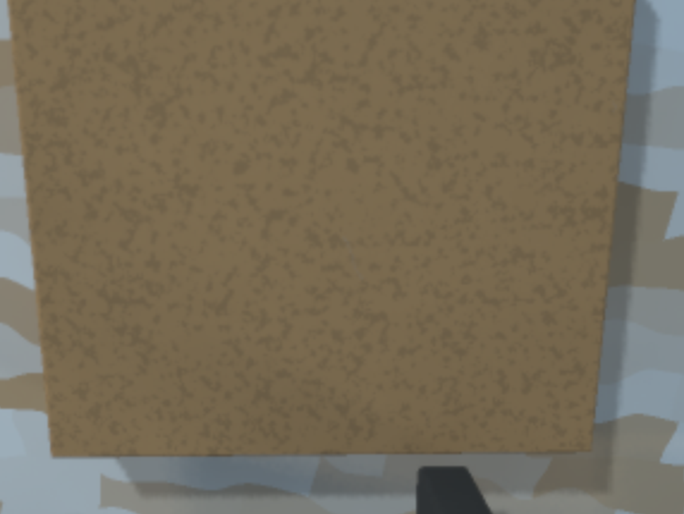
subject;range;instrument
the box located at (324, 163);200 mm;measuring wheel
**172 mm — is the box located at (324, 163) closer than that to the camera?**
No.

